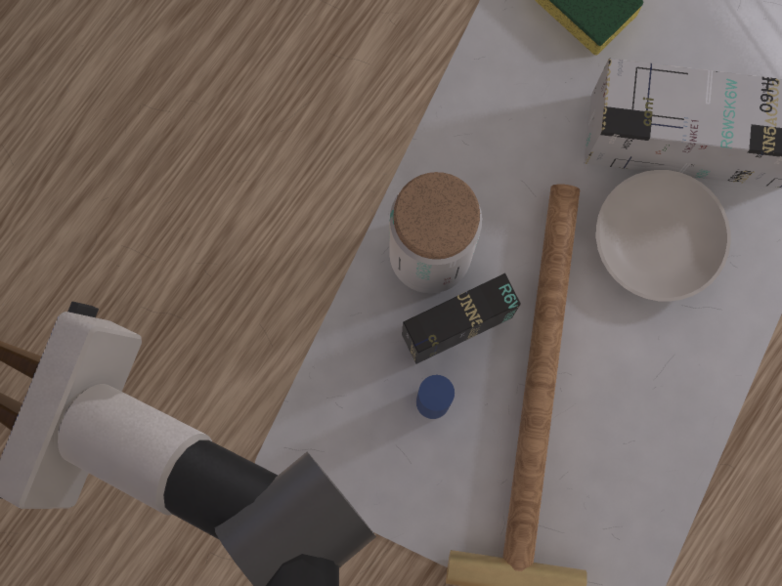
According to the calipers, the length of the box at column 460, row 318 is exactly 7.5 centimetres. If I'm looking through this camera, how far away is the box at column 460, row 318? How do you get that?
Real size = 7.5 cm (given)
Edge pixels: (407, 344), (514, 292)
Size in the image = √((514 - 407)² + (344 - 292)²) = 119 px
Focal length ≈ 1290 px
Depth = focal length · real size / size in the image = 1290 · 7.5 / 119 = 81.3 cm
